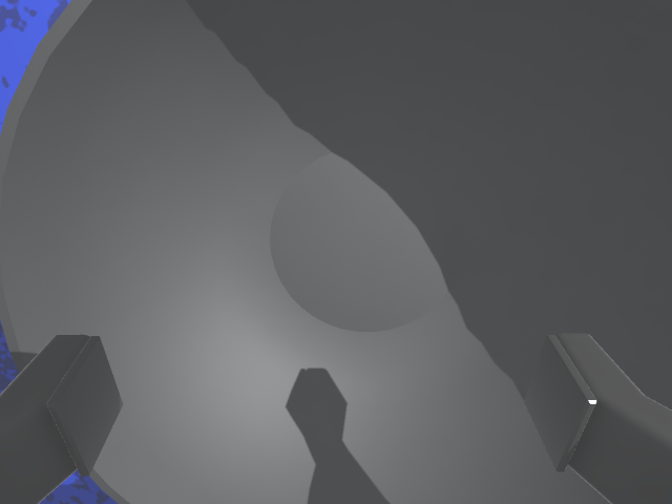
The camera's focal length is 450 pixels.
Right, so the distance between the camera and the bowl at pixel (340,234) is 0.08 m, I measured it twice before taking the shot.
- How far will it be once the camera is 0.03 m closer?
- 0.05 m.
